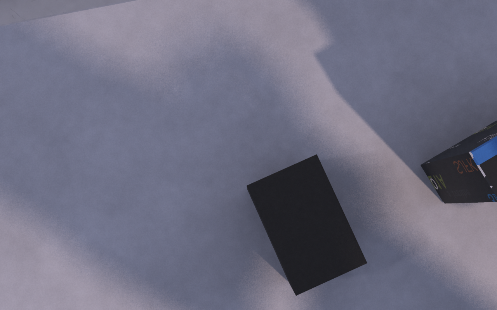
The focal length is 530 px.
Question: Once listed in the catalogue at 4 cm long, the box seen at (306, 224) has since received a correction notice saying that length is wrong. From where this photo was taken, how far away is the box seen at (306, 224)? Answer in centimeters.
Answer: 27.6

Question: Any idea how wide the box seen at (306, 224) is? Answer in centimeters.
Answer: 4.1

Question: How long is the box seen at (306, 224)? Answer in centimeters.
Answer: 6.2

